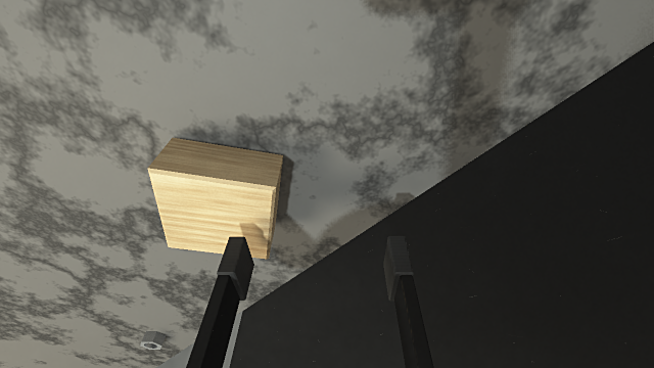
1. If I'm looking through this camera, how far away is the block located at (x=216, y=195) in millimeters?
134
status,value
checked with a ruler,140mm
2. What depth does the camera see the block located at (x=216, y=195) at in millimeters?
140
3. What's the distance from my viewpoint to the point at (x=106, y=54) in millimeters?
127
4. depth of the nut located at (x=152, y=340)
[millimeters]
298
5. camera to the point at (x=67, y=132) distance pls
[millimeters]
152
